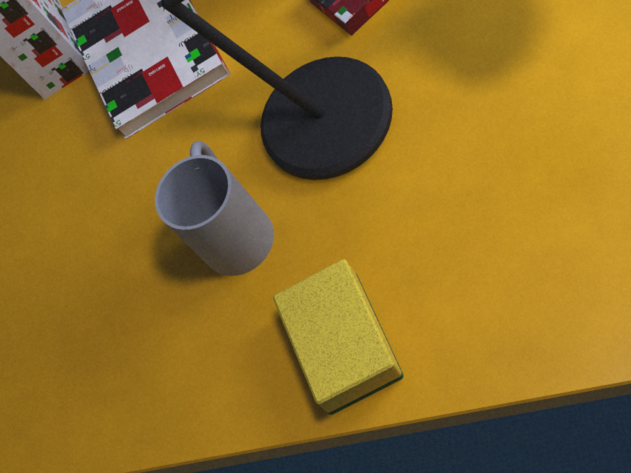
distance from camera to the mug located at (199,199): 43.1 inches.
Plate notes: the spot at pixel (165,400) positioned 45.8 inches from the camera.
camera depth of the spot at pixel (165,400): 45.8 inches.
